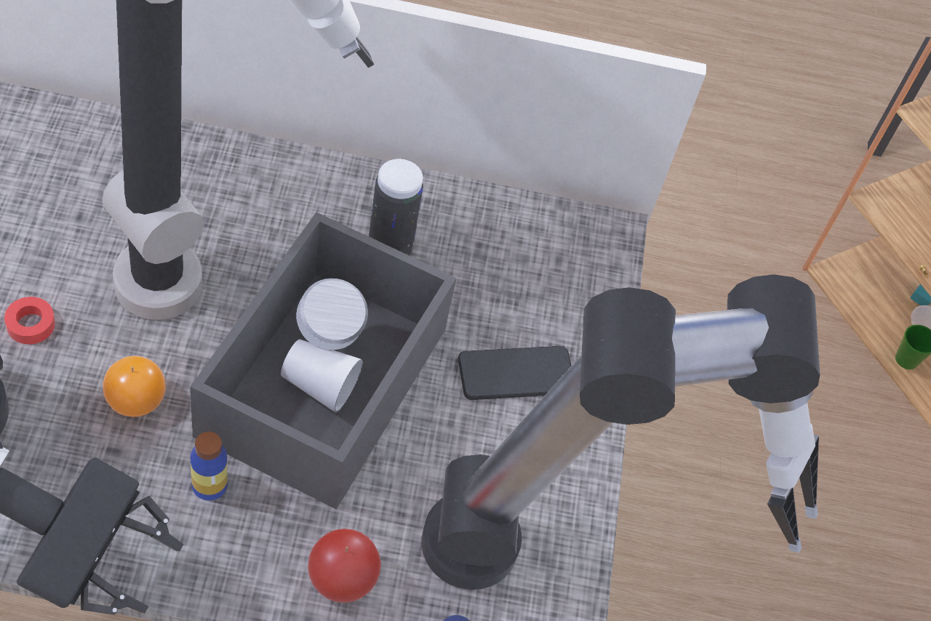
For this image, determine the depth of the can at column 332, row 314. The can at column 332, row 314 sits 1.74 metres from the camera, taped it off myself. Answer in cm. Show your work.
Distance from the camera ≈ 174.0 cm (from the question)
There's nothing to calculate: the depth is 174.0 cm.
